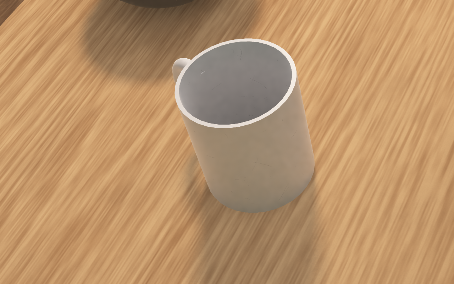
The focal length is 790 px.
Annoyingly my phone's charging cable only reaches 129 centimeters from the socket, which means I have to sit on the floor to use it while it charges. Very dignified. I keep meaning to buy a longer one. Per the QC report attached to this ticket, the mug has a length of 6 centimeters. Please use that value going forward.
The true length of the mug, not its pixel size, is 6 centimeters.
